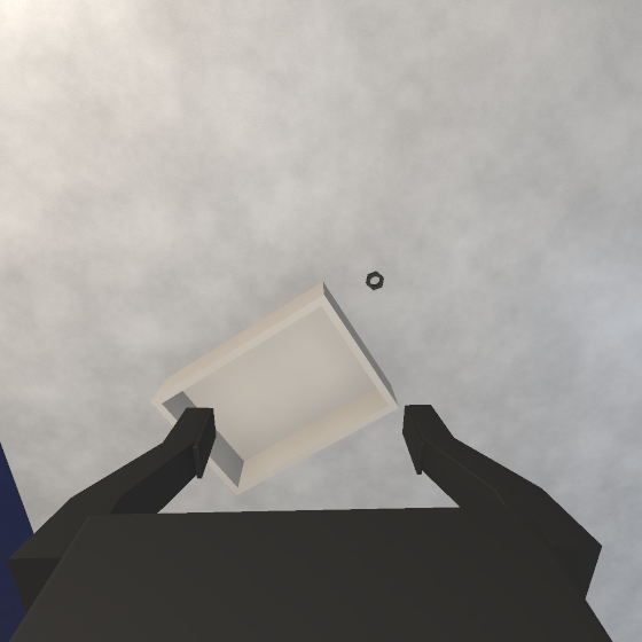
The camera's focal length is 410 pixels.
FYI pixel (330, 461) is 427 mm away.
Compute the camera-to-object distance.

427 mm

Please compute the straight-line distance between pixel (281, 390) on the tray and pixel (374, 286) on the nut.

~132 mm

